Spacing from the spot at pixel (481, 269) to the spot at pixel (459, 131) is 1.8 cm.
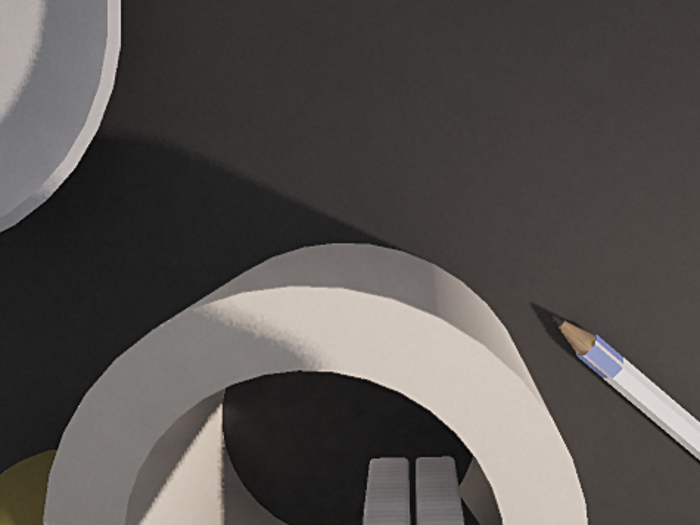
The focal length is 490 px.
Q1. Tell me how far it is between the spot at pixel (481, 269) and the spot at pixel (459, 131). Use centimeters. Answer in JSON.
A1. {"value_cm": 1.8}

